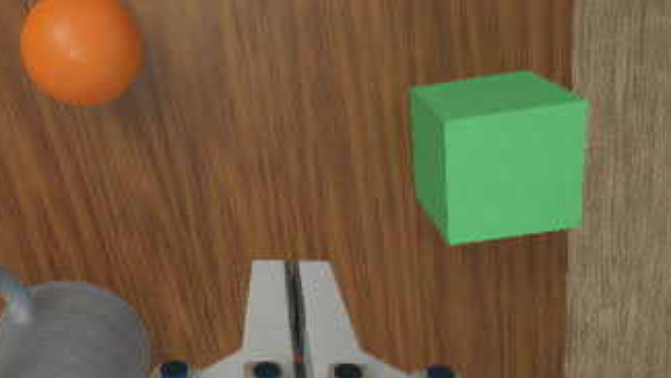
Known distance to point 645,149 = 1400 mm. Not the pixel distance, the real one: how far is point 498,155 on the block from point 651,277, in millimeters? 1449 mm
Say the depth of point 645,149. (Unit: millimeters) 1400 mm
